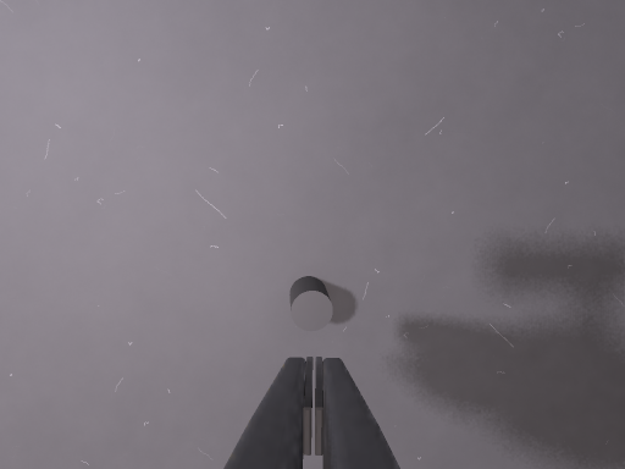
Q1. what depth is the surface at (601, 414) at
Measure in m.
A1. Maybe 0.262 meters.

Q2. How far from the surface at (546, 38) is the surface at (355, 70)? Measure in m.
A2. Around 0.099 meters.

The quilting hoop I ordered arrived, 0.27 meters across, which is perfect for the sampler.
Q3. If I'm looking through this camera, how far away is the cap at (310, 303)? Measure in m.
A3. Approximately 0.21 meters.

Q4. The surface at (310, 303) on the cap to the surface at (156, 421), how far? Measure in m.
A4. Straight line: 0.115 meters.

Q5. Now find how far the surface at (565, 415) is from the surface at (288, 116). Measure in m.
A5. About 0.234 meters, straight-line.

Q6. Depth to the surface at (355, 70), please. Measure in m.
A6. It's 0.222 meters away.

